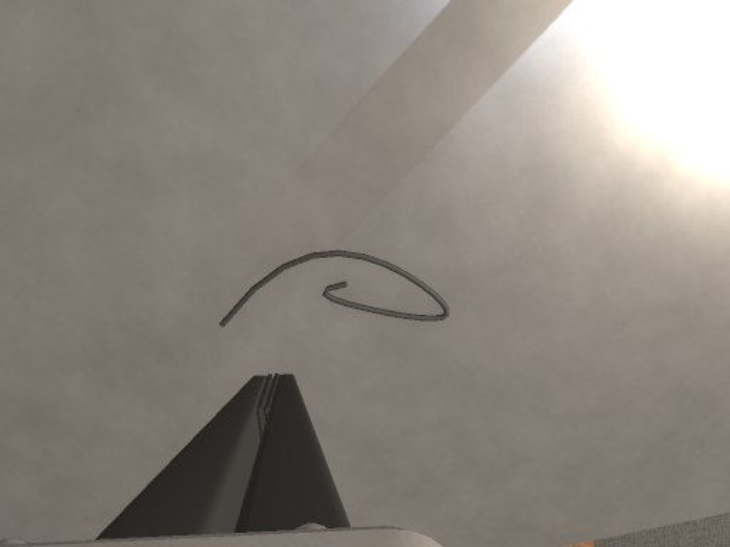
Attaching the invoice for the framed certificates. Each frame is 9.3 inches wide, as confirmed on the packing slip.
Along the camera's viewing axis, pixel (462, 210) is 14.3 inches out.
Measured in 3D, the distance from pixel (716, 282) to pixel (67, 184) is 20.6 inches.
